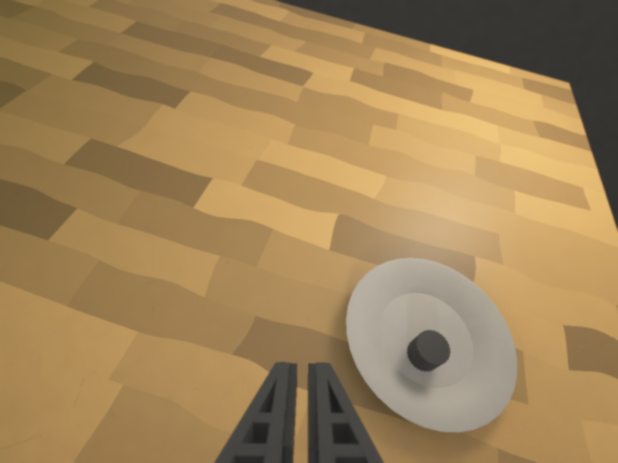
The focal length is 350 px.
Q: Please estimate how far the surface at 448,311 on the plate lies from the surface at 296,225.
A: Approximately 190 millimeters.
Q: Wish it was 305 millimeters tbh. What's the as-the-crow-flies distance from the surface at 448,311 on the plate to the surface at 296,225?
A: Approximately 190 millimeters.
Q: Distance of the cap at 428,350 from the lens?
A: Approximately 314 millimeters.
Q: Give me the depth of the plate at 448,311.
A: Approximately 368 millimeters.
